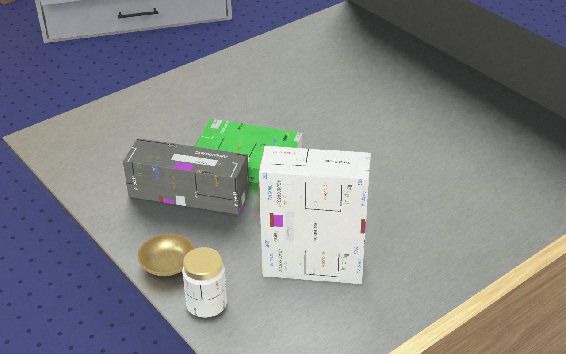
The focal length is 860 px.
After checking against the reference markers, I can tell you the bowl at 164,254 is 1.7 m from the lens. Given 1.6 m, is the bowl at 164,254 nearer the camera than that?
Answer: no
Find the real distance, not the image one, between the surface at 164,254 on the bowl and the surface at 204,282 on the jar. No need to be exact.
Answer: 0.2 m
